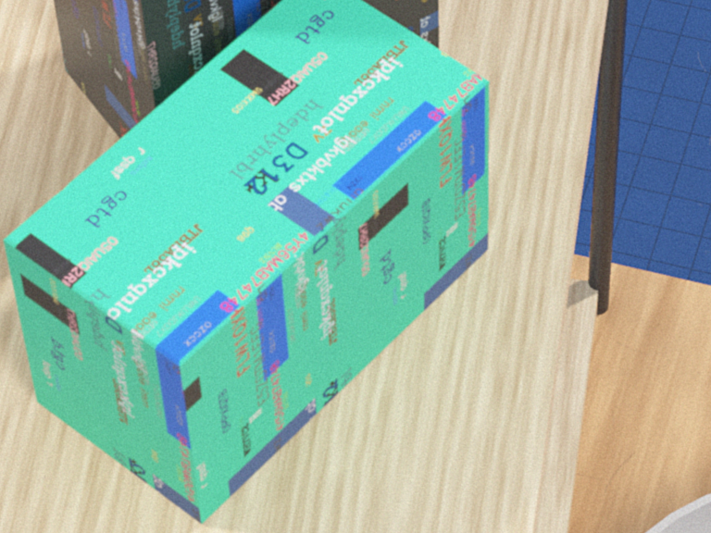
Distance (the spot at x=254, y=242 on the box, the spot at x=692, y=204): 144.2 centimeters
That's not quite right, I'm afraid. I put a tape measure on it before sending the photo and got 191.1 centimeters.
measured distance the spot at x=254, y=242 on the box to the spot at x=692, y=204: 191.1 centimeters
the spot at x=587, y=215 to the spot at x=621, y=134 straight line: 10.7 centimeters
